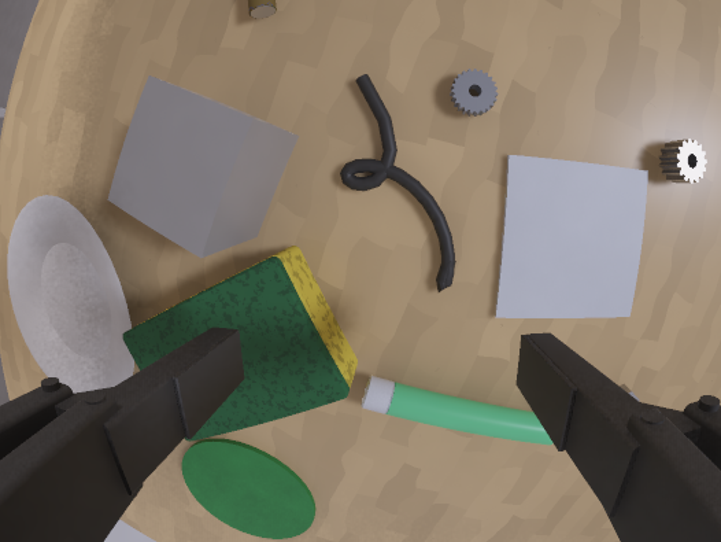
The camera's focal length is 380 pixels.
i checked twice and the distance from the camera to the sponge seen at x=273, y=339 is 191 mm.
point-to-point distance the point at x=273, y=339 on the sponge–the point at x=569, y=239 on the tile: 174 mm
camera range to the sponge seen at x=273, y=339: 191 mm
